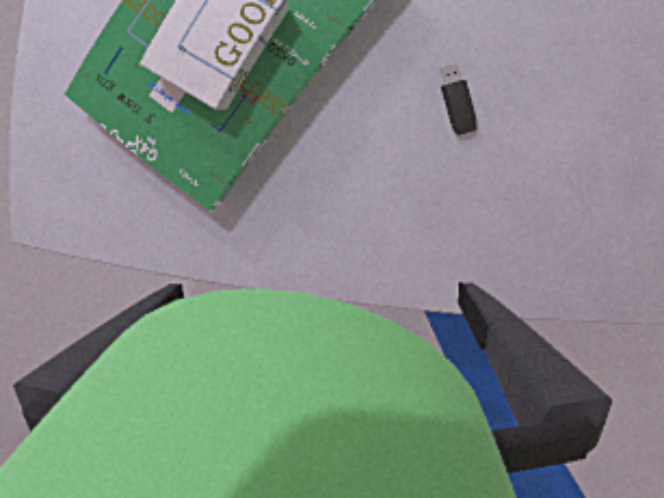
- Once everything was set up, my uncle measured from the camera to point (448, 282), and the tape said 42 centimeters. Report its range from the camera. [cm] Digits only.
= 42
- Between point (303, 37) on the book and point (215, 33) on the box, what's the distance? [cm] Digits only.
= 7.2
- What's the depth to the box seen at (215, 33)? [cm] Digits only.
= 27.3
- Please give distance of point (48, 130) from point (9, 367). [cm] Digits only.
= 230.6
